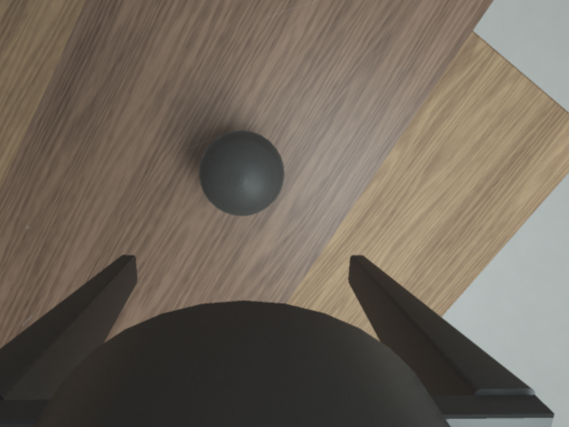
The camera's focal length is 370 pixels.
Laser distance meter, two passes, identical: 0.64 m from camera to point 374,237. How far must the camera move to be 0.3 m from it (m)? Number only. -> 0.34
